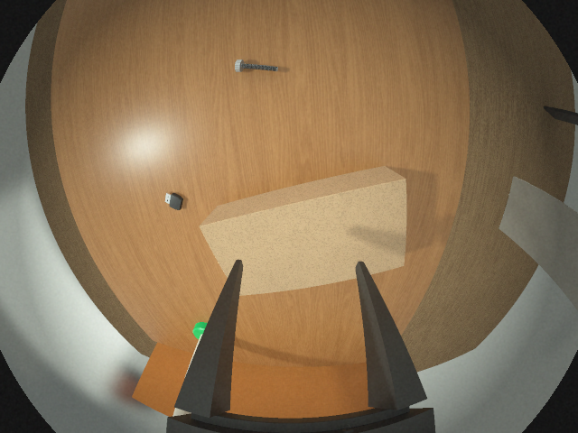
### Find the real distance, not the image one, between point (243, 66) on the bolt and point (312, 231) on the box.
18.3 cm

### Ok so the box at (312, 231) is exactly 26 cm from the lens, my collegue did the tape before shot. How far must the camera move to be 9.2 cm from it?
16.8 cm

